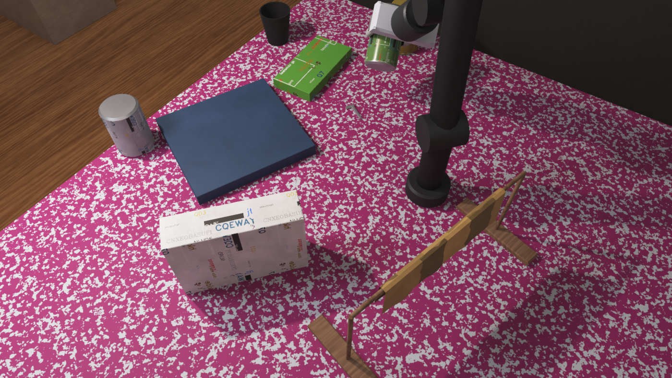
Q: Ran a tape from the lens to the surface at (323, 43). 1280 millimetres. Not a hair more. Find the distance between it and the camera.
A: 1280 millimetres
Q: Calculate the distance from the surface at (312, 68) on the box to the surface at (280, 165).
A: 313 millimetres
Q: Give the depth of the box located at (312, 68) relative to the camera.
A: 1219 millimetres
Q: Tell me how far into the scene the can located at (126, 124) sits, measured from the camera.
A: 998 millimetres
